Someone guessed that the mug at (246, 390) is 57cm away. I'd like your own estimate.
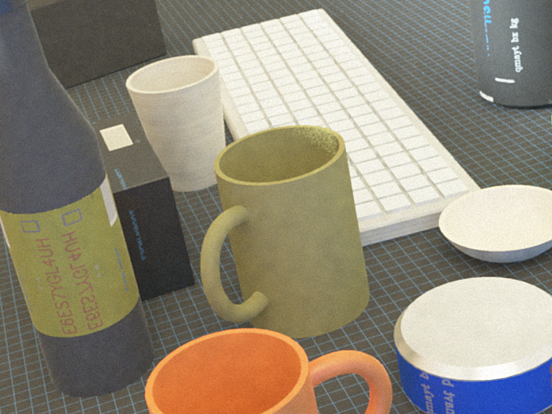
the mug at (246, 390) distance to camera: 52.9cm
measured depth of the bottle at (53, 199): 56.8cm
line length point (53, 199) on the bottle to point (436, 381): 20.6cm
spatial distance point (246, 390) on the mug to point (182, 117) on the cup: 30.5cm
